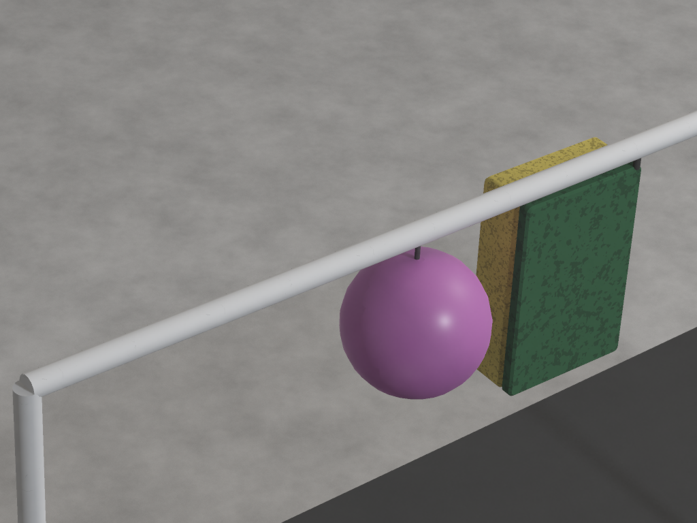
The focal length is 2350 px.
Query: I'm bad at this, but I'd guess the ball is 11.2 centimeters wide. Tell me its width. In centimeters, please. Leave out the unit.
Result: 5.6
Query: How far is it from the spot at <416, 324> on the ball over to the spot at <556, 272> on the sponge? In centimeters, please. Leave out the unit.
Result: 9.2
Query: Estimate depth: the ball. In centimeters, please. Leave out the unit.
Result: 84.2
